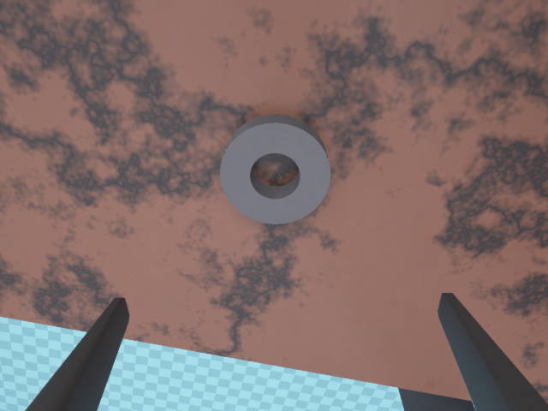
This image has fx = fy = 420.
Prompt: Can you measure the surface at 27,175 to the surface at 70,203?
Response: 3.3 centimeters

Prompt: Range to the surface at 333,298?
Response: 33.4 centimeters

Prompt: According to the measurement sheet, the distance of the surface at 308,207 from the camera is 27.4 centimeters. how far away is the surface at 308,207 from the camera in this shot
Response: 27.4 centimeters

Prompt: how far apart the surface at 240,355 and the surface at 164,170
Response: 18.3 centimeters

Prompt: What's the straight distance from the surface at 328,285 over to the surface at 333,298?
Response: 1.4 centimeters

